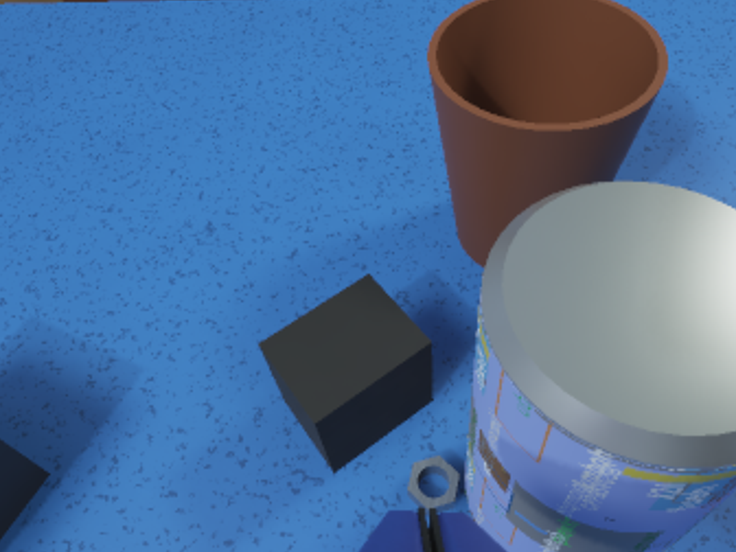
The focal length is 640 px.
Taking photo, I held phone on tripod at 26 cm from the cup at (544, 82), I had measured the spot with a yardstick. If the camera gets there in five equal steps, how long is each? 5.2 cm
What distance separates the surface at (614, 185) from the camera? roughly 14 cm
